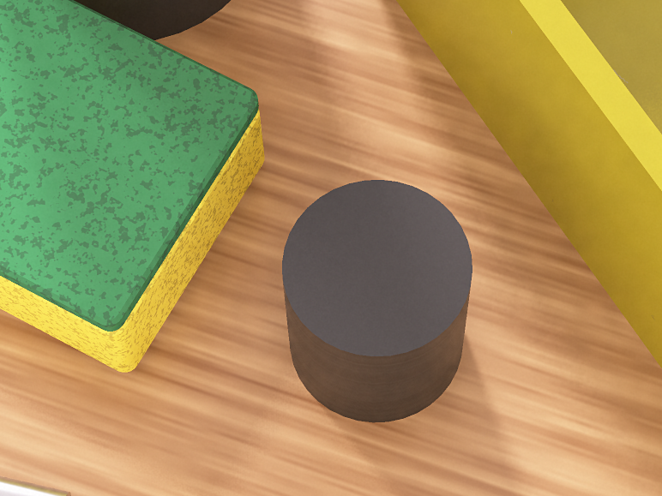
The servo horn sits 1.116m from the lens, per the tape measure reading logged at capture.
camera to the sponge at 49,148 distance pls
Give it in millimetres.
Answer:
484 mm
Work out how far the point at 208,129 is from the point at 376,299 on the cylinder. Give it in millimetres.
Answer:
64 mm
